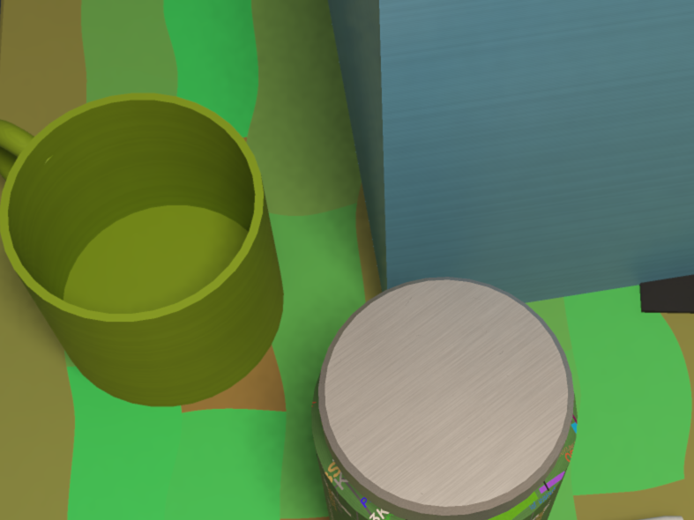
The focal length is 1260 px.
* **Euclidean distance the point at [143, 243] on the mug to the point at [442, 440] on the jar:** 21.3 centimetres
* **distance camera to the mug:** 51.9 centimetres
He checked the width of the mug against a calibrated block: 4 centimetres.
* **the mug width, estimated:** 4 centimetres
